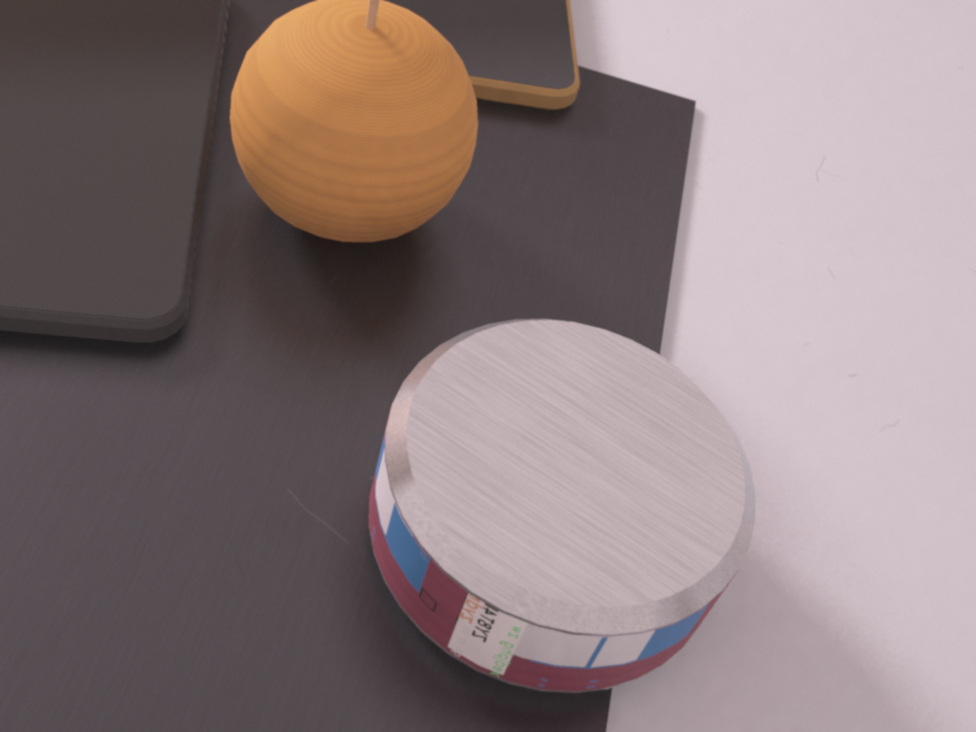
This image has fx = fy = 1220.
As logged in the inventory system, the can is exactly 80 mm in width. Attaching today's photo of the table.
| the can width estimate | 80 mm |
